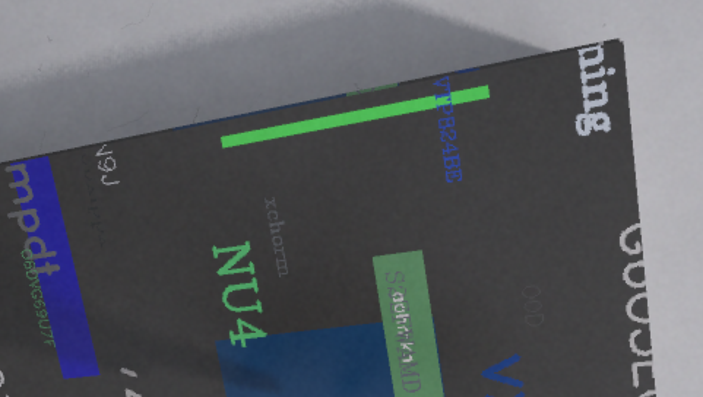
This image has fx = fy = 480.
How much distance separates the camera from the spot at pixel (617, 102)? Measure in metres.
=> That's 0.125 m.
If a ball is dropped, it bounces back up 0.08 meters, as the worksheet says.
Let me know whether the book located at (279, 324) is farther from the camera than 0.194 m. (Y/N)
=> N
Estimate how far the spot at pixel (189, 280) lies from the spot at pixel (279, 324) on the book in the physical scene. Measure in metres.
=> About 0.029 m.
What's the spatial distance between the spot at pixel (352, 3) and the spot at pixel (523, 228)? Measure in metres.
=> Roughly 0.085 m.
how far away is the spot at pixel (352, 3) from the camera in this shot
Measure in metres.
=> Approximately 0.154 m.
